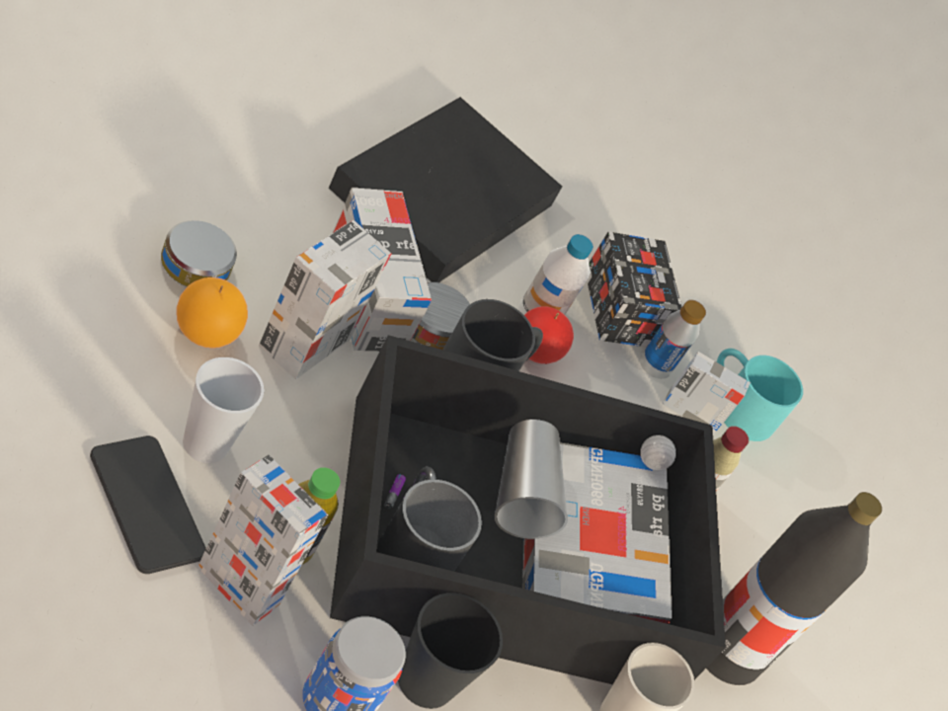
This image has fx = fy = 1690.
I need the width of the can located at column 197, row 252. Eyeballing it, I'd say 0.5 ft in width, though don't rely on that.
Approximately 0.3 ft.
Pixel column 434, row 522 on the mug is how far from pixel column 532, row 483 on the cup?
~0.4 ft
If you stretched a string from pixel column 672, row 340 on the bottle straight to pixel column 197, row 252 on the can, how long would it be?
About 2 ft.
